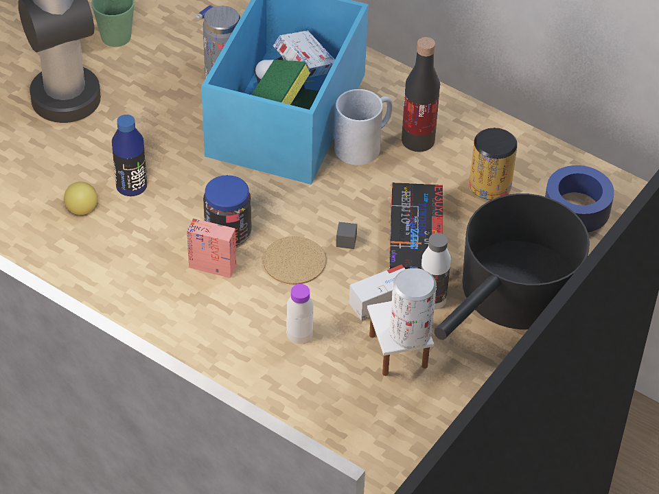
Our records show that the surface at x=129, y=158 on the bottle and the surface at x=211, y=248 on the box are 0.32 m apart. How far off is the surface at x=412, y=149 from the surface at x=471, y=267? 0.52 m
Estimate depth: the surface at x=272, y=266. 4.14 m
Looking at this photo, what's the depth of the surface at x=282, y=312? 4.05 m
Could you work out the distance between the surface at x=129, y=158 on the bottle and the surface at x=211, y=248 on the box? 0.32 m
